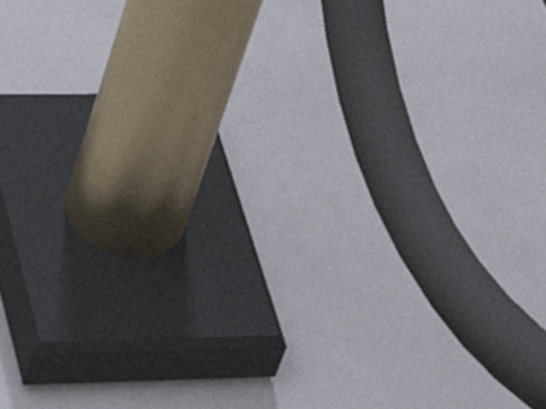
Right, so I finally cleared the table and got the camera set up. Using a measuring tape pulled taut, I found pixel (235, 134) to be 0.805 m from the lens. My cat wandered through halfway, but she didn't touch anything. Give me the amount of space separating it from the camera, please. 0.805 m
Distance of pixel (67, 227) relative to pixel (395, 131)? approximately 0.159 m
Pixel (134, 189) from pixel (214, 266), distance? approximately 0.031 m
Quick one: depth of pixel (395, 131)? approximately 0.608 m
